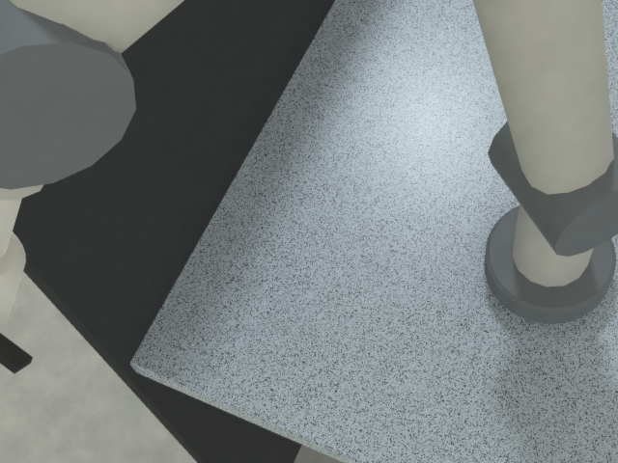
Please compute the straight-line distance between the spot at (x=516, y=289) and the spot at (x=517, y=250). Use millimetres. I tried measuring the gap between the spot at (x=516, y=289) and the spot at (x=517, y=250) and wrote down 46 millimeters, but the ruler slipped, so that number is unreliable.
Approximately 41 mm
